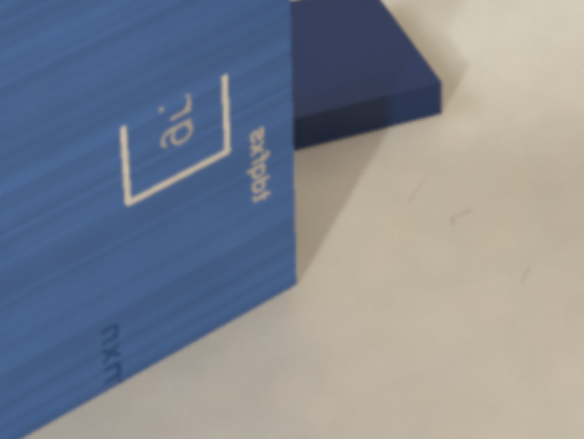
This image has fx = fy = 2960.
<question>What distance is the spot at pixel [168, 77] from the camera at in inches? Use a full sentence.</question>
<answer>Measured from the camera, the spot at pixel [168, 77] is 23.5 inches away.</answer>
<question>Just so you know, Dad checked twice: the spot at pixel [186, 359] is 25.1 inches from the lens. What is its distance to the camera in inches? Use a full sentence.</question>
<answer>The scene depth at the spot at pixel [186, 359] is 25.1 inches.</answer>
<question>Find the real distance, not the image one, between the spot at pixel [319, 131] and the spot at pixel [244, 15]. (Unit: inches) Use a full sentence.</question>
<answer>Taking depth into account, the spot at pixel [319, 131] and the spot at pixel [244, 15] are 3.8 inches apart.</answer>
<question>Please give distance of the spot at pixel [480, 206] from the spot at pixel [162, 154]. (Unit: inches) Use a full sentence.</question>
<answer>Going straight from the spot at pixel [480, 206] to the spot at pixel [162, 154] covers 4 inches.</answer>
